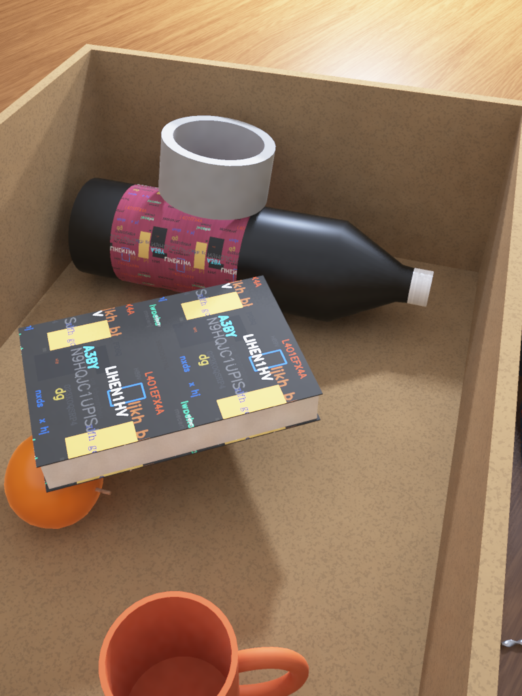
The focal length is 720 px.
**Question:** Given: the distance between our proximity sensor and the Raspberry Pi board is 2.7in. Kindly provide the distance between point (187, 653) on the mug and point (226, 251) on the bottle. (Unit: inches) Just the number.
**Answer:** 12.3

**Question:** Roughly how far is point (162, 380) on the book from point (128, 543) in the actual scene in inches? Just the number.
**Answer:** 4.5

